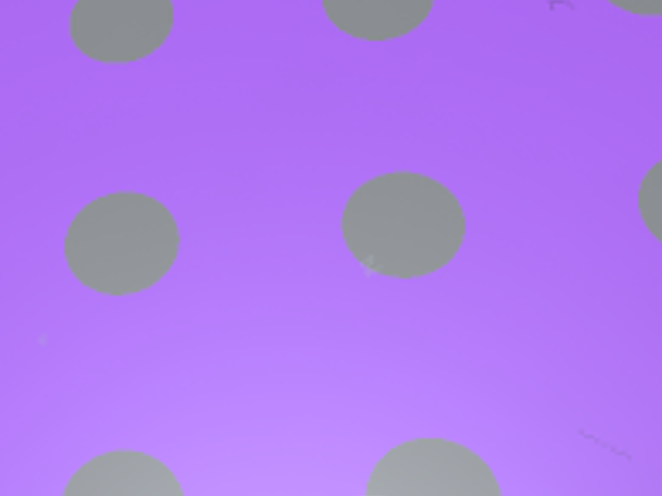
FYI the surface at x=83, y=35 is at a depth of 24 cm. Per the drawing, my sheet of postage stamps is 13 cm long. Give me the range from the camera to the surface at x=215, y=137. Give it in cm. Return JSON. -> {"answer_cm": 23}
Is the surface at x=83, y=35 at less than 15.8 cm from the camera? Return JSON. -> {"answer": false}
